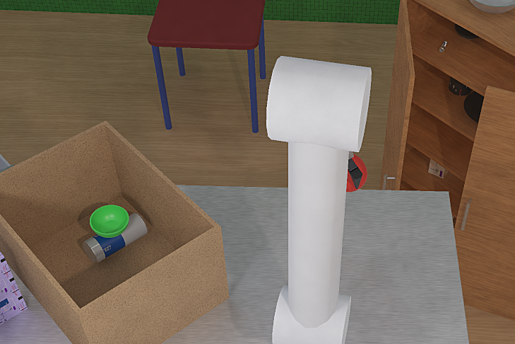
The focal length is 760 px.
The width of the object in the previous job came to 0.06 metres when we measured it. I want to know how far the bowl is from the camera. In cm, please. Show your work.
Real span ≈ 7.8 cm
Edges: (90, 221), (128, 221)
Span in pixels = 128 − 90 = 38 px
Depth = focal length × real span / span in pixels = 760 × 7.8 / 38 = 156.0 cm
